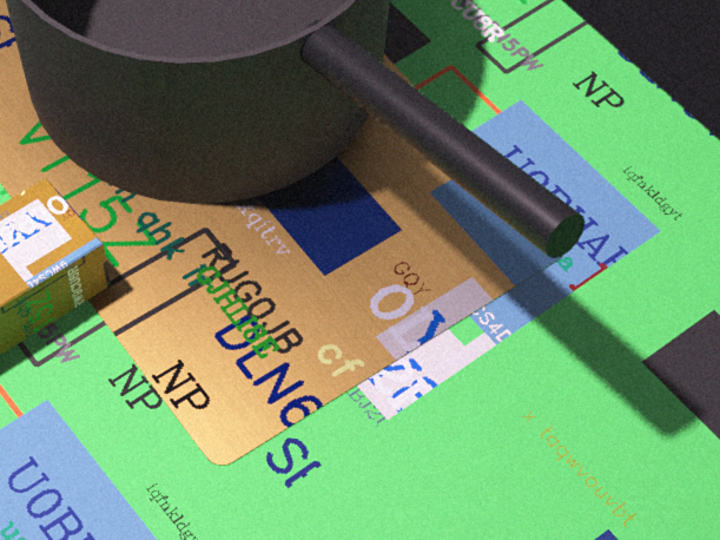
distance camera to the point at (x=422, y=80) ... 93 cm
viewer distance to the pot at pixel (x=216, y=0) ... 95 cm
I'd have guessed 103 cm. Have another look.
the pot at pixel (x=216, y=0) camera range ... 95 cm
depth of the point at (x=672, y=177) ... 90 cm
